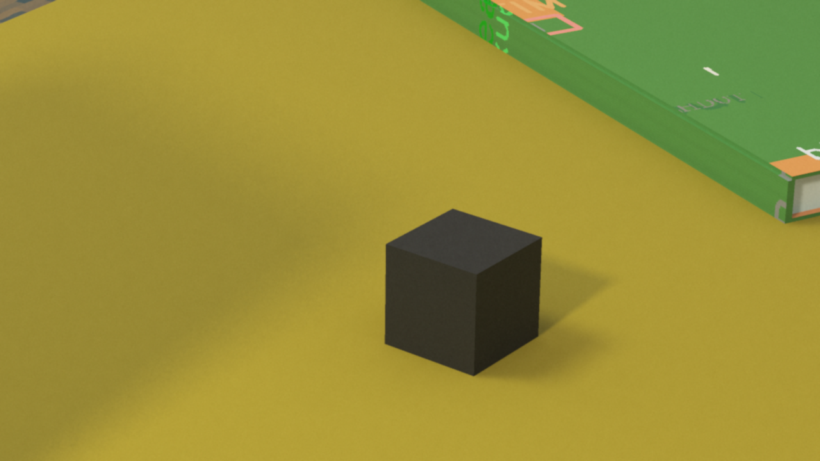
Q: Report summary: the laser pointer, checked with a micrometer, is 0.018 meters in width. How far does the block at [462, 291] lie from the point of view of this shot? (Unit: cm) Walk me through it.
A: Actual span ≈ 3.3 cm
Edges: (385, 289), (539, 295)
Apparent span = √((539 - 385)² + (295 - 289)²) = 154 px
Focal length ≈ 2480 px
Depth = focal length · actual span / apparent span = 2480 · 3.3 / 154 = 53.1 cm
